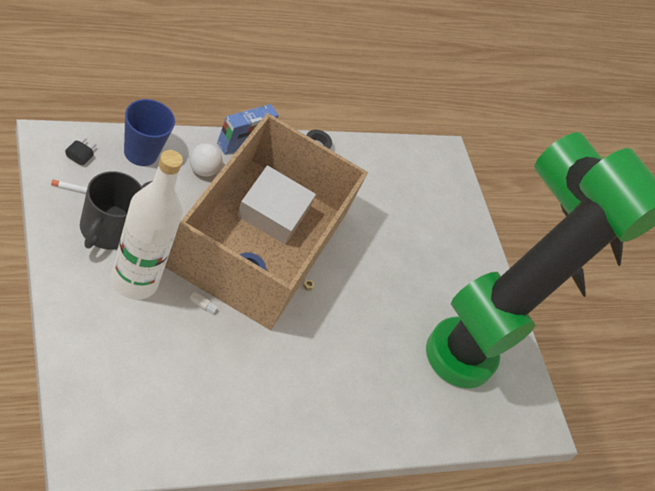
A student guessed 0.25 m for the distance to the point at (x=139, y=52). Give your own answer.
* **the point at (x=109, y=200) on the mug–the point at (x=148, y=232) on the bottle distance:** 0.24 m
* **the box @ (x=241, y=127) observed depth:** 1.9 m
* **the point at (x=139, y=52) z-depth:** 3.34 m
